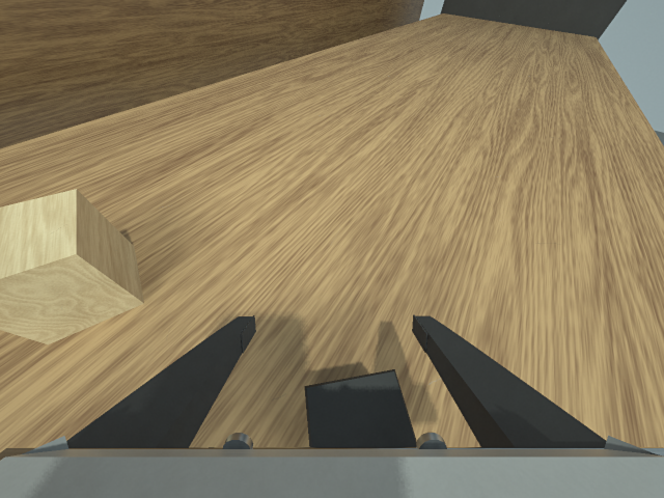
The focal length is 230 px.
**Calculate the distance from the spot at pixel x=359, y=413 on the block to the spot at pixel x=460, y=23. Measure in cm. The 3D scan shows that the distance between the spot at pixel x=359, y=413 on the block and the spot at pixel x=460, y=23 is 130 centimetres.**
130 cm

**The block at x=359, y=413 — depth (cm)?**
7.7 cm

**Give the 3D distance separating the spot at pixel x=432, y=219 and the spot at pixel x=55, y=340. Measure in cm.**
24.4 cm

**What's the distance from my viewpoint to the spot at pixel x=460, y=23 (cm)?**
86.9 cm

